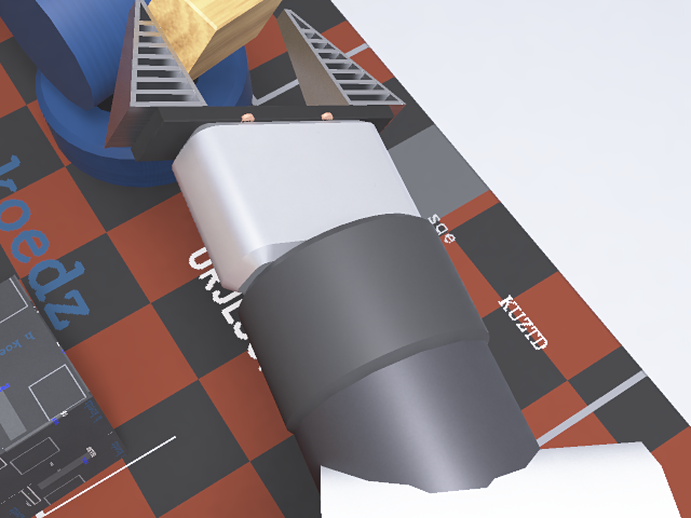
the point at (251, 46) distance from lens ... 64.1 cm
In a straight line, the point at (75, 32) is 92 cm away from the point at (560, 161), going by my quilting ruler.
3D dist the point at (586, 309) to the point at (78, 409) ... 25.3 cm
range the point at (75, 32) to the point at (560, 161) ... 92 cm
